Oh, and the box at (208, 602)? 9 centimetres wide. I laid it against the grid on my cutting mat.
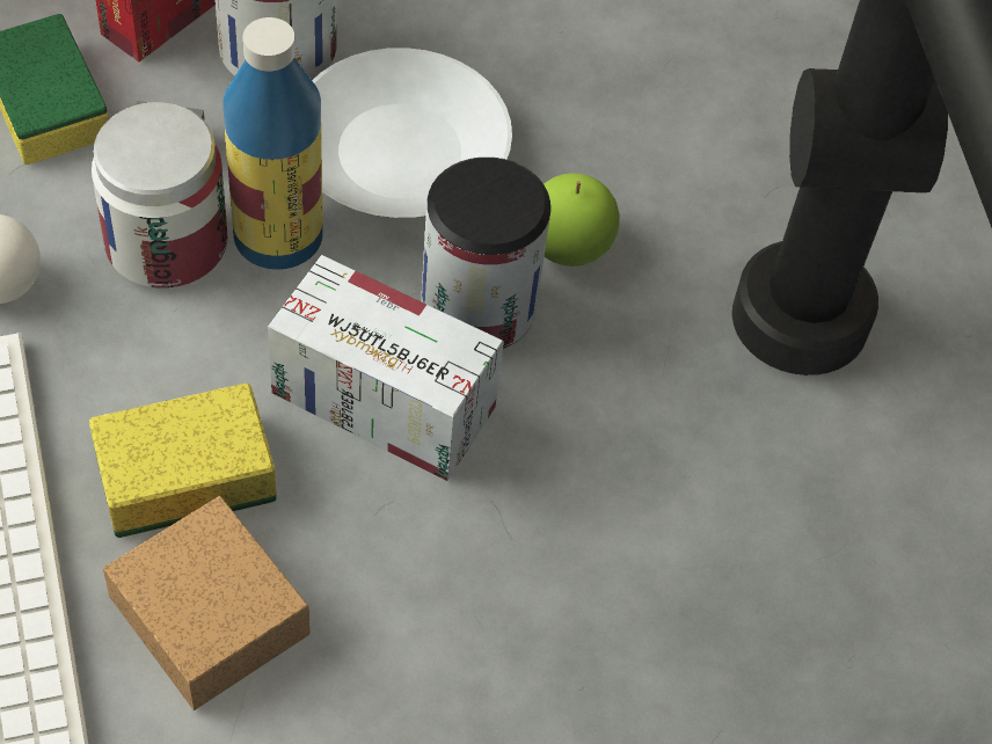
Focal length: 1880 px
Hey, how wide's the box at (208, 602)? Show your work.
True span ≈ 9.0 cm, as given
So the width is 9.0 cm.
